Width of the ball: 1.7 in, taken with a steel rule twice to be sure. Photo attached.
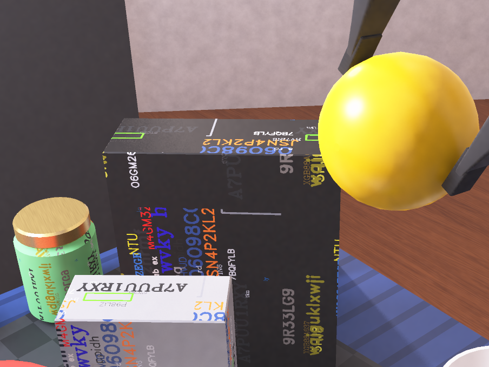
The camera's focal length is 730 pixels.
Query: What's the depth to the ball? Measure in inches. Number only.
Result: 8.1
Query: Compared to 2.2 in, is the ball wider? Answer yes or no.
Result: No
